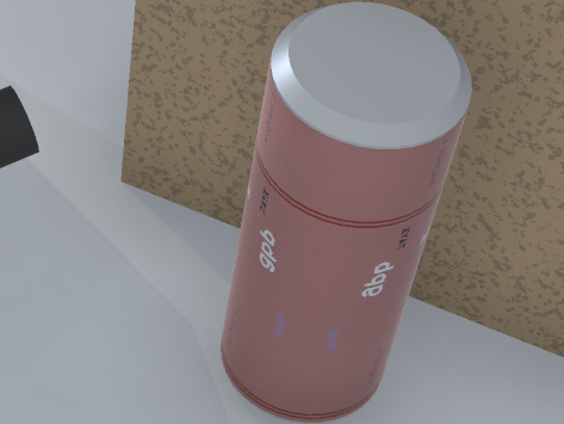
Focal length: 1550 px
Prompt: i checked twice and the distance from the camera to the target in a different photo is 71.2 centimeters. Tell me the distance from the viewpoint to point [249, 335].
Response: Roughly 46.1 centimeters

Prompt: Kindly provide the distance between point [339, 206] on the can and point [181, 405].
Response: Roughly 11.1 centimeters

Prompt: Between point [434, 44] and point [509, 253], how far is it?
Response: Roughly 10.7 centimeters

